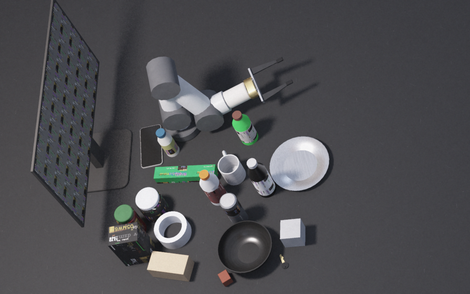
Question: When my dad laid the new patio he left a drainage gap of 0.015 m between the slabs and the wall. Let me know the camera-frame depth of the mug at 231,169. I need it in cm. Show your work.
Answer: True span ≈ 6.9 cm
Edges: (221, 173), (239, 161)
Span in the image = √((239 - 221)² + (173 - 161)²) = 22 px
Focal length ≈ 1250 px
Depth = focal length × true span / span in the image = 1250 × 6.9 / 22 = 392.0 cm
